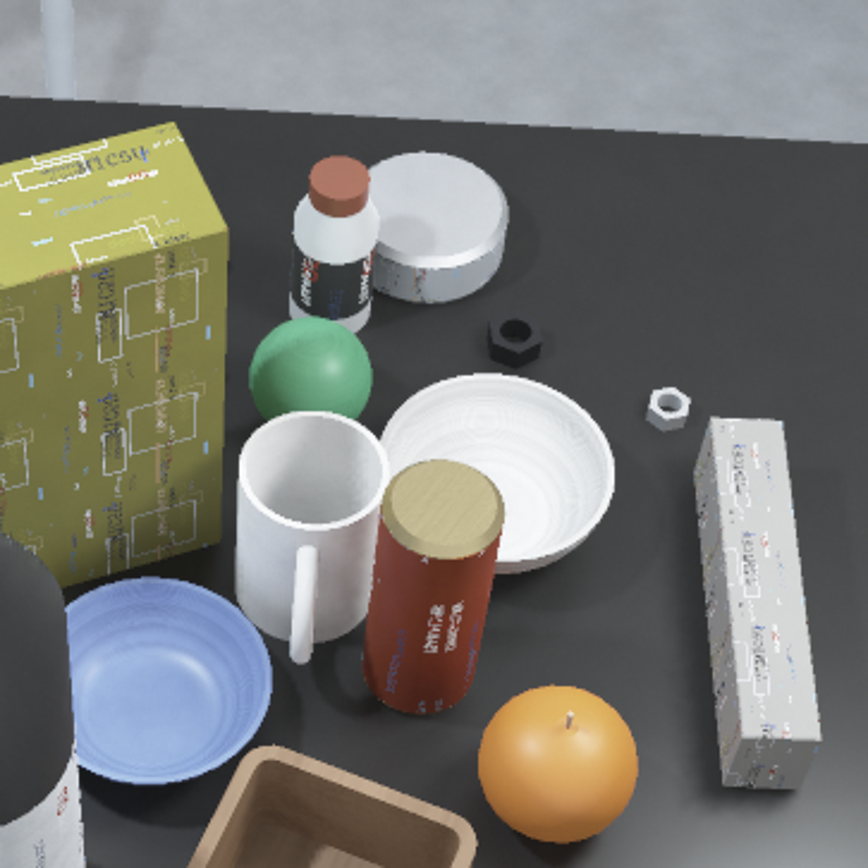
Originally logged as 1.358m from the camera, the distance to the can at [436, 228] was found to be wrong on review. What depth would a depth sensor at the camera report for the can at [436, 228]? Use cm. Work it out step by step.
Real size ≈ 6.7 cm
Edges: (379, 228), (505, 228)
Size in pixels = 505 - 379 = 126 px
Focal length ≈ 2270 px
Distance = focal length · real size / size in pixels = 2270 · 6.7 / 126 = 120.7 cm
